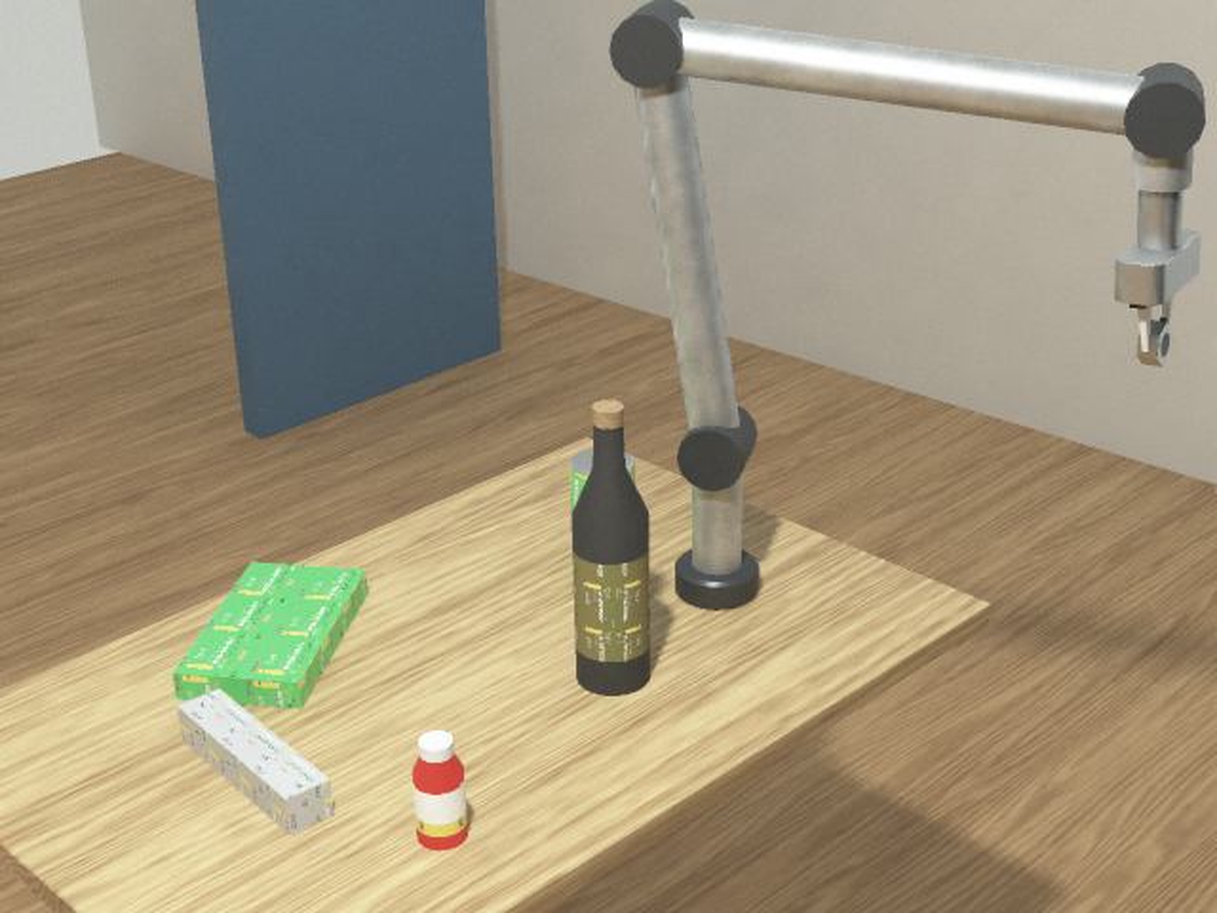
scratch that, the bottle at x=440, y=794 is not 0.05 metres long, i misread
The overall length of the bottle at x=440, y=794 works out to 0.11 metres.
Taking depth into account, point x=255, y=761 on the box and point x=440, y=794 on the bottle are 0.2 metres apart.
